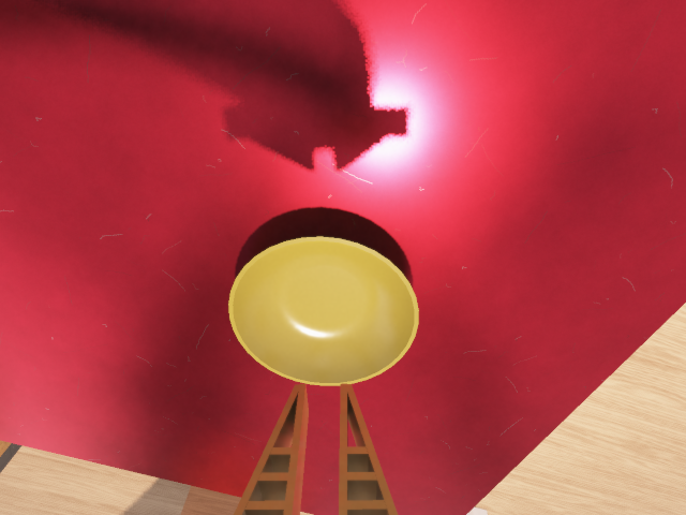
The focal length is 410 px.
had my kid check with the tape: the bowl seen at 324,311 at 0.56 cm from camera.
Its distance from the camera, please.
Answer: I think there's been a mix-up: it looks like 31.7 cm, not 0.56 cm.
